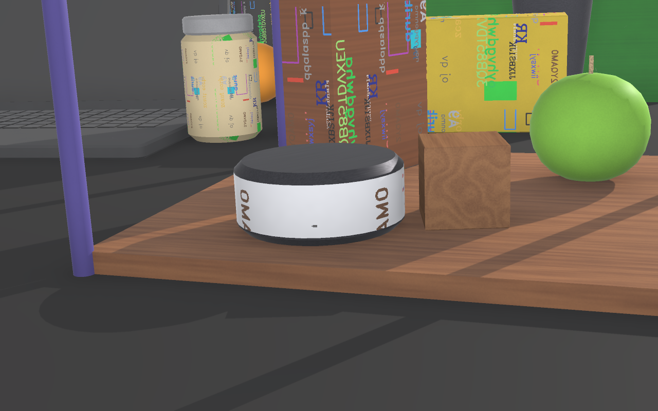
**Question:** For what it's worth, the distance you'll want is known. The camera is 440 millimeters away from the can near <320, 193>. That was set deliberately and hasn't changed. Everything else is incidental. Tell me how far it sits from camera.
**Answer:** 440 millimeters

